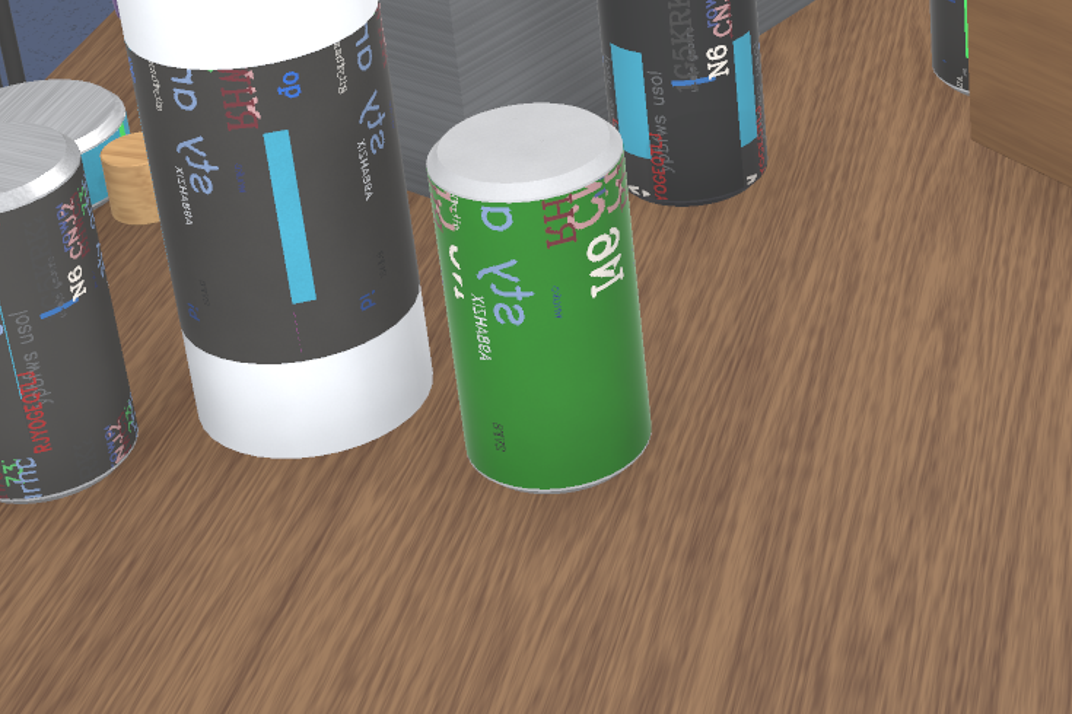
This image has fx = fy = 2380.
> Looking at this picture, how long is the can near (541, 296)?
0.13 metres
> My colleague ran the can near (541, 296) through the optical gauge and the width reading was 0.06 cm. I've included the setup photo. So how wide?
I think there's been a mix-up: it looks like 0.06 metres, not 0.06 cm.
